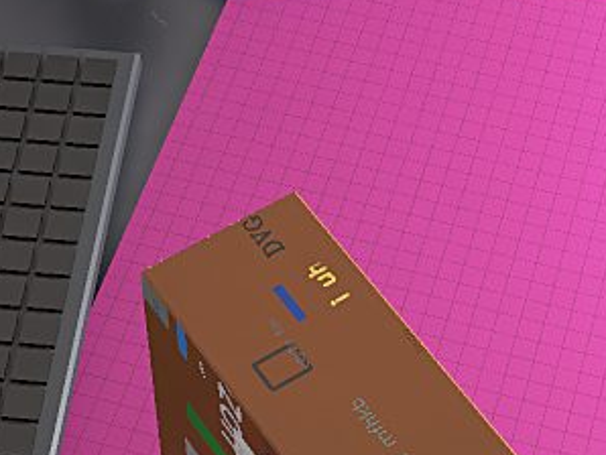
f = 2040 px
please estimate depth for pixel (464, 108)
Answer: 1000 mm.
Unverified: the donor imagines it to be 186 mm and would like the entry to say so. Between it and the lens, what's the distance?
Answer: 1000 mm.
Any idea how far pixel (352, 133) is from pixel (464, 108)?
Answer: 57 mm.
